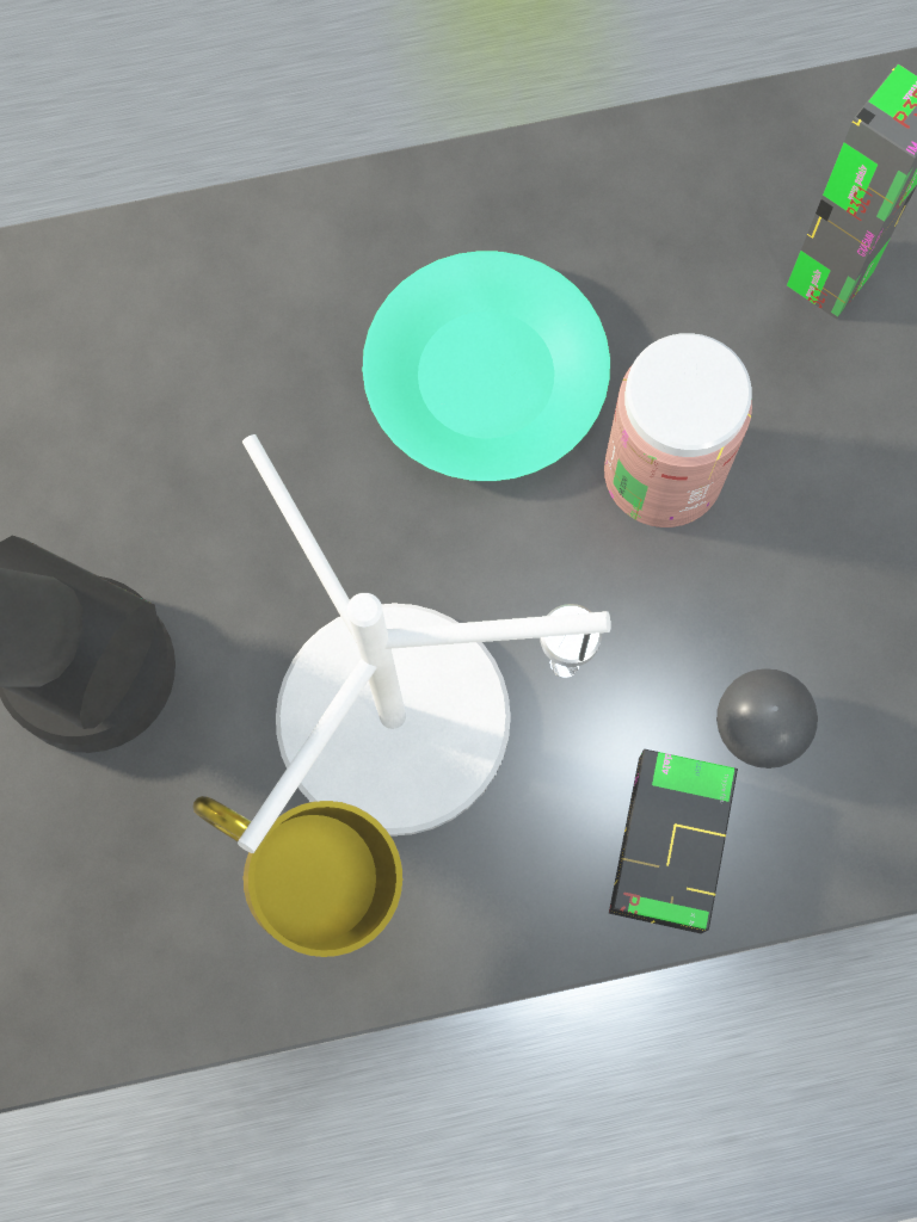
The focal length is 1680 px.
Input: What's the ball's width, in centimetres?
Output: Around 5.5 centimeters across.
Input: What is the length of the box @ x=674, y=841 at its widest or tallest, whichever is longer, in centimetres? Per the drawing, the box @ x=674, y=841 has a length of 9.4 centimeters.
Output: 9.4 centimeters.
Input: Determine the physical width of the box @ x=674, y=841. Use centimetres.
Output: 5.5 centimeters wide.
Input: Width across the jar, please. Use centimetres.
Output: 6.8 centimeters
